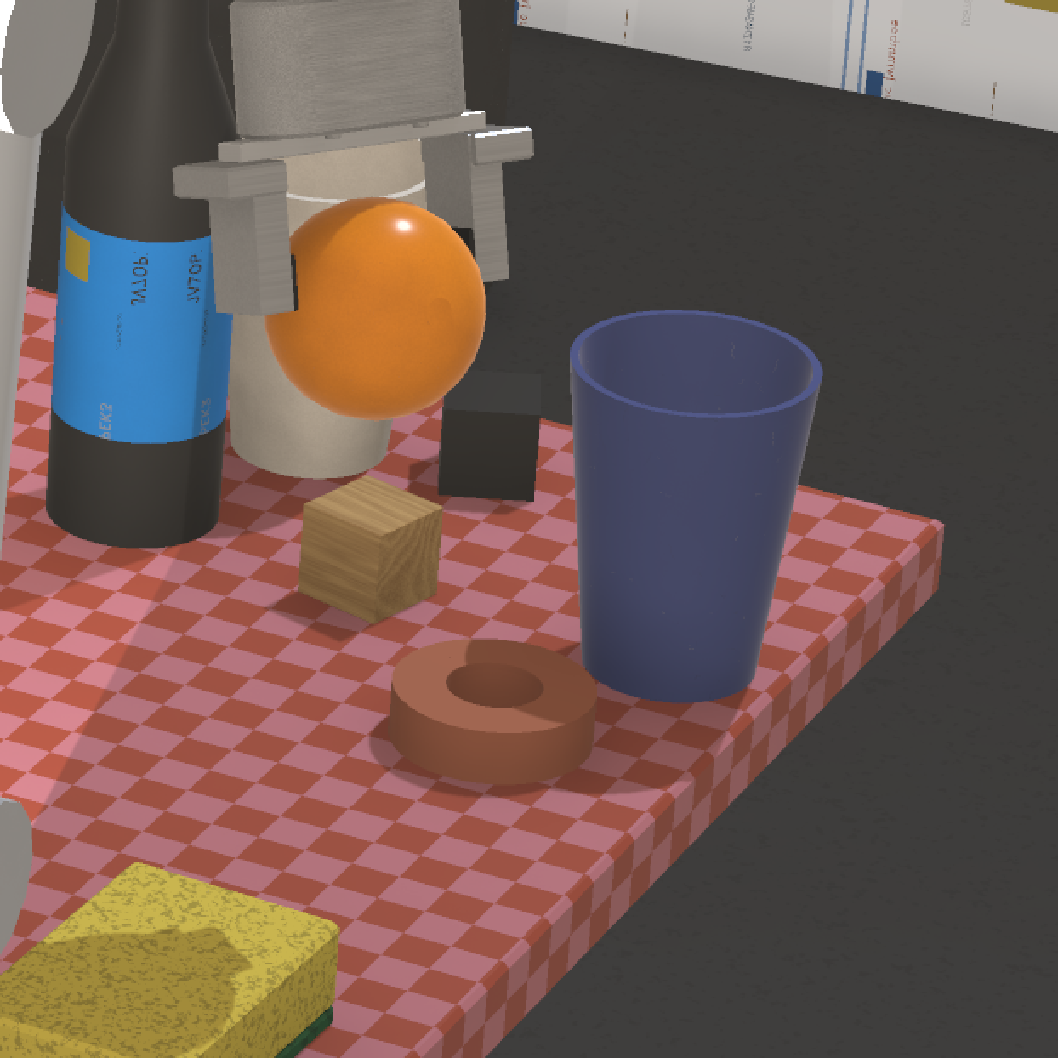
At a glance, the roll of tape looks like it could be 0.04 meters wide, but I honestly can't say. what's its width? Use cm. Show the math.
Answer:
Depth ≈ 293.9 cm
Edges: (390, 703), (595, 719)
Span in the image = √((595 − 390)² + (719 − 703)²) = 206 px
Focal length ≈ 9010 px
Physical span = depth × span in the image / focal length = 293.9 × 206 / 9010 = 6.7 cm
